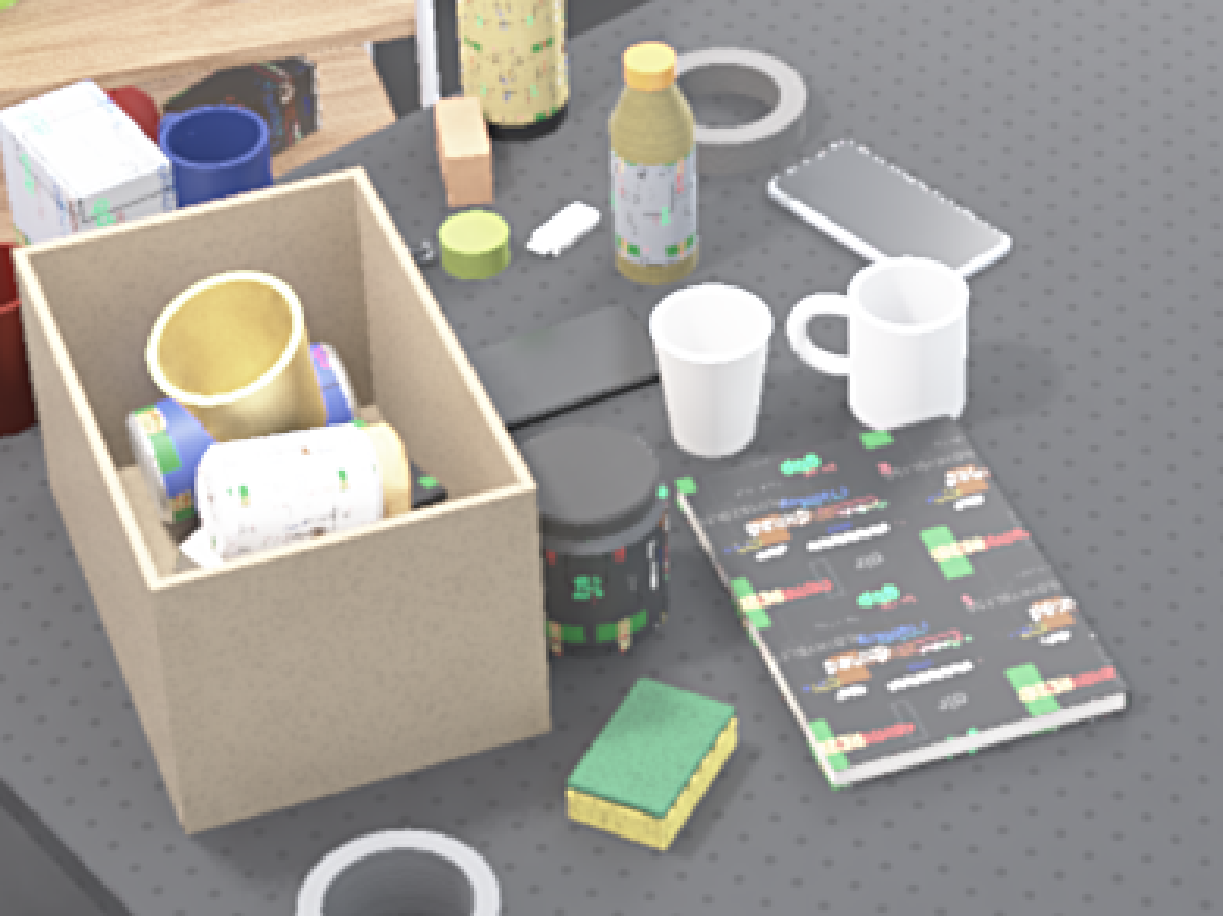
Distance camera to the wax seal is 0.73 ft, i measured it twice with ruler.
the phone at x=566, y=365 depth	7.4 ft
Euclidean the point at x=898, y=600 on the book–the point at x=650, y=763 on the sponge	0.6 ft
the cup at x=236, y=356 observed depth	6.6 ft
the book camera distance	6.8 ft
